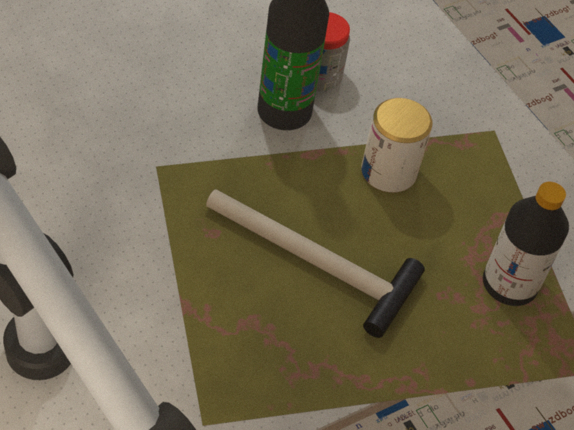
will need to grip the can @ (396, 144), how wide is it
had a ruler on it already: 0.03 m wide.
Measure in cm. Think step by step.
True span = 3.0 cm, as given
Answer: 3.0 cm
